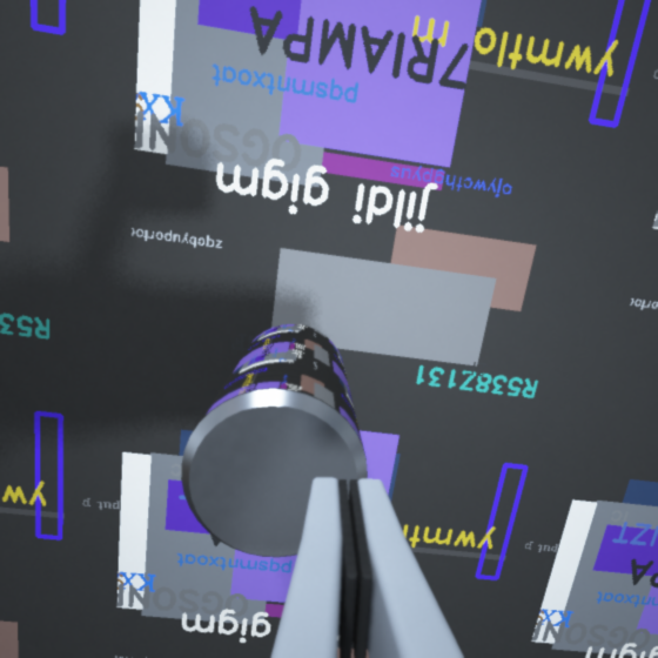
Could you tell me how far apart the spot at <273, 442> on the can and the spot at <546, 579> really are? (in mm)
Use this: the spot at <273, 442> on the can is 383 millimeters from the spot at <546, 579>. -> 383
